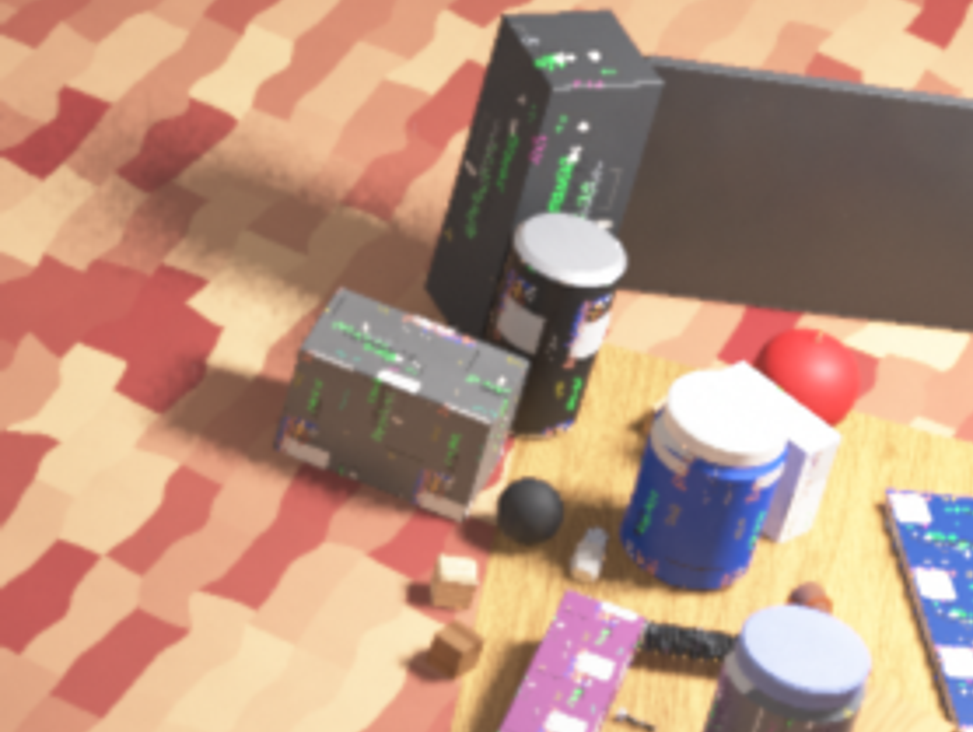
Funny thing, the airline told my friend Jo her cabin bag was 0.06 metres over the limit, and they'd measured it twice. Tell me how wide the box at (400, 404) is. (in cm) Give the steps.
Distance ≈ 368.1 cm
Opposite edges: (296, 364), (502, 444)
Apparent span = √((502 − 296)² + (444 − 364)²) = 221 px
Focal length ≈ 6460 px
Physical span = distance × apparent span ÷ focal length = 368.1 × 221 ÷ 6460 = 12.6 cm
